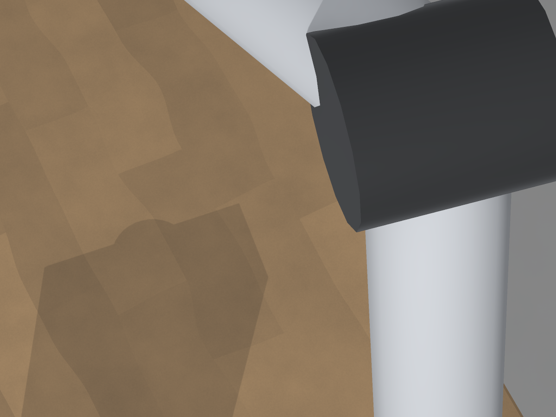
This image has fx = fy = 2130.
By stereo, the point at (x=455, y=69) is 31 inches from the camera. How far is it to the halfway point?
15.5 inches

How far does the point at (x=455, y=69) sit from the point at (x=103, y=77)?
about 29.9 inches

